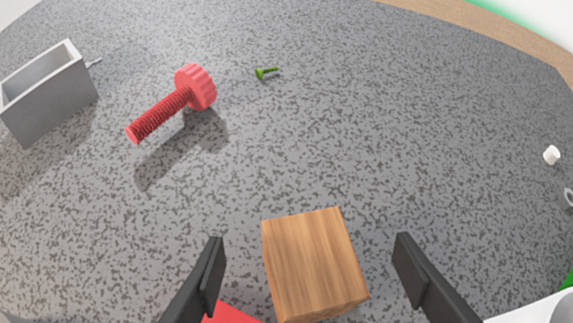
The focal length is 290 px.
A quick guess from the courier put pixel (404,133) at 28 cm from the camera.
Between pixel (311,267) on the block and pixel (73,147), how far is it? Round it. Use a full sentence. The direct distance between pixel (311,267) on the block and pixel (73,147) works out to 27 cm.
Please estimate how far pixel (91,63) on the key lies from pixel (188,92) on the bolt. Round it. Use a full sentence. The vector from pixel (91,63) on the key to pixel (188,92) on the bolt has a length of 22 cm.
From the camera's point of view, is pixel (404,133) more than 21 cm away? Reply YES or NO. YES
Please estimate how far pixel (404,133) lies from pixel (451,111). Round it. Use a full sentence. The direct distance between pixel (404,133) and pixel (451,111) works out to 9 cm.
